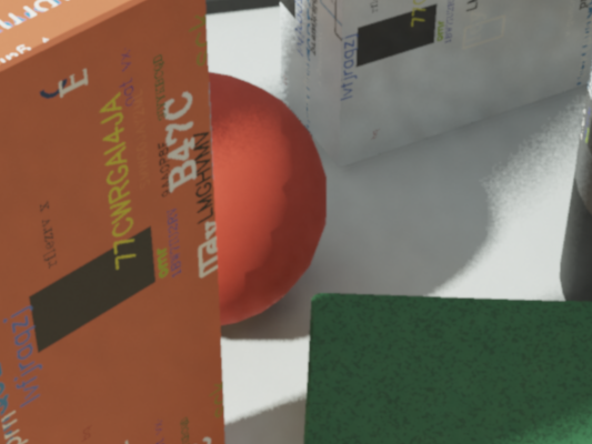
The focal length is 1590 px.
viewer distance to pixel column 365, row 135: 503 mm
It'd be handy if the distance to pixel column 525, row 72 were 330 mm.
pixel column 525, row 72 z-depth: 520 mm
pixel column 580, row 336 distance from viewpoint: 403 mm
